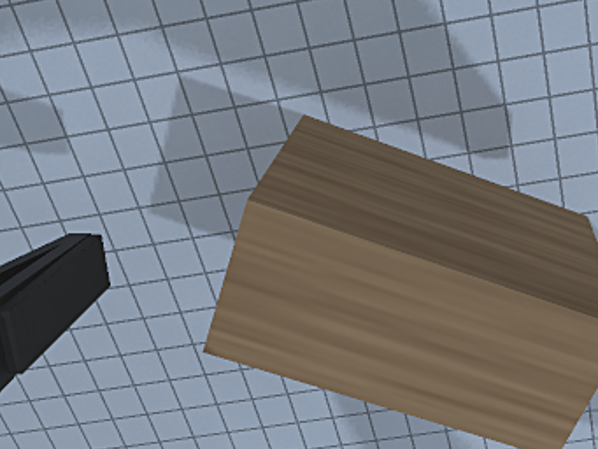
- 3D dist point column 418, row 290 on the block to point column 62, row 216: 0.107 m
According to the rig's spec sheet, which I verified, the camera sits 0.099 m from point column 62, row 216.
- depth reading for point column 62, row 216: 0.099 m
